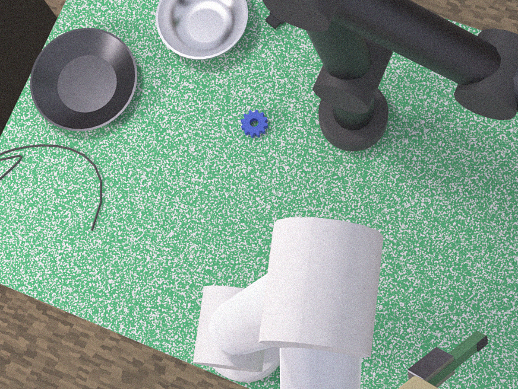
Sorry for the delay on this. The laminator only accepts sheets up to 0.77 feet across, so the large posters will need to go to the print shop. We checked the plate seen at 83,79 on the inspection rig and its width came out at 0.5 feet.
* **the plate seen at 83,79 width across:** 0.5 feet
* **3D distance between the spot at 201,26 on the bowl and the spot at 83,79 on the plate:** 0.6 feet
